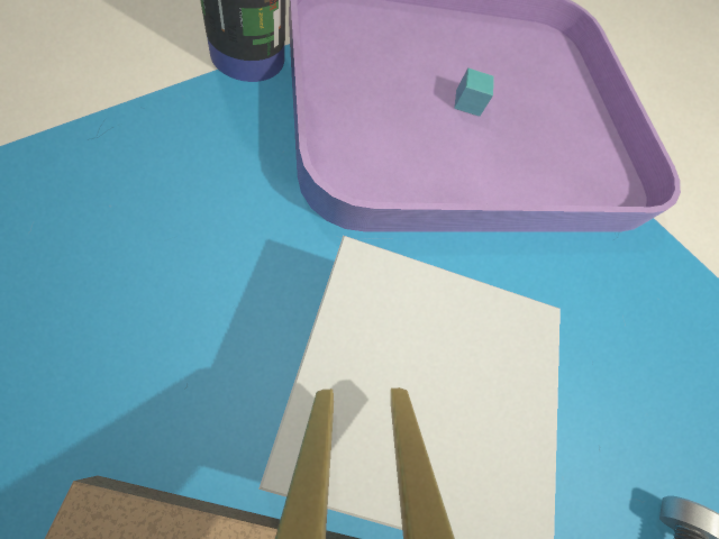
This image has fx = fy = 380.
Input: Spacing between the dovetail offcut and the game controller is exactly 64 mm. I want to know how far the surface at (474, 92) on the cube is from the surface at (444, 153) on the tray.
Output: 46 mm
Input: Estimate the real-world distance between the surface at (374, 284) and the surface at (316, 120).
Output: 128 mm
